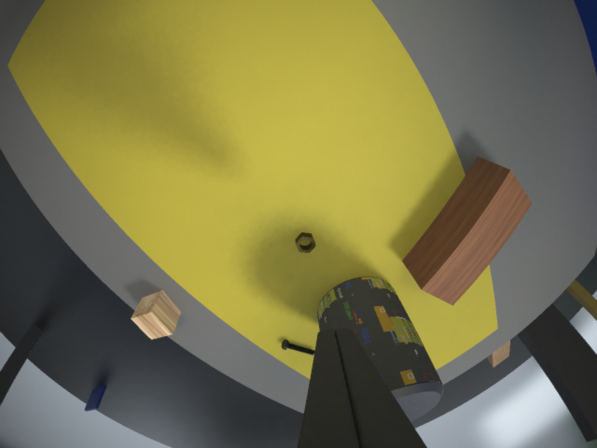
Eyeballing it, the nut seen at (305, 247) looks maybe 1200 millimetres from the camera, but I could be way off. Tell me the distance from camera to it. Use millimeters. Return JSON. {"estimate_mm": 189}
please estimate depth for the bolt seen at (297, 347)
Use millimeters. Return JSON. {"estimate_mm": 237}
